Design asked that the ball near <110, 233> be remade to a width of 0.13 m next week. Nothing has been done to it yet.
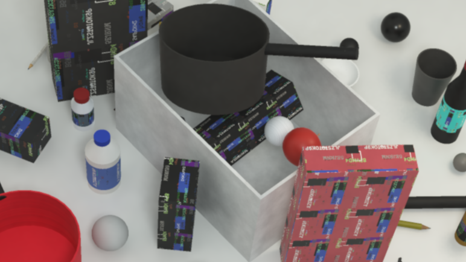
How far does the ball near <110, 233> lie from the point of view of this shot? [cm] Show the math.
Physical size ~ 6.5 cm
Edge pixels: (92, 233), (128, 233)
Apparent size = 128 - 92 = 36 px
Focal length ~ 1040 px
Depth = focal length * physical size / apparent size = 1040 * 6.5 / 36 = 187.8 cm
